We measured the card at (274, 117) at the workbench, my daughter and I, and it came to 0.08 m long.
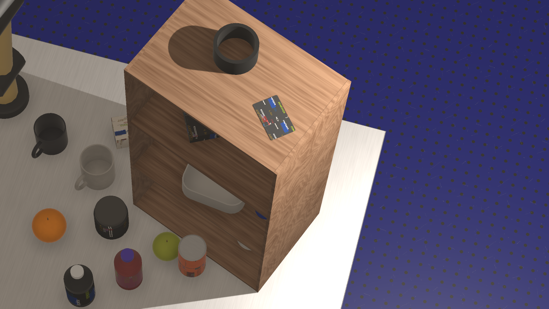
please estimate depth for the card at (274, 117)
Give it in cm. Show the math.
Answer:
Physical size ≈ 8.0 cm (given)
Endpoints: (264, 99), (283, 135)
Size in the image = √((283 − 264)² + (135 − 99)²) = 41 px
Focal length ≈ 1460 px
Distance = focal length × physical size ÷ size in the image = 1460 × 8.0 ÷ 41 = 284.9 cm
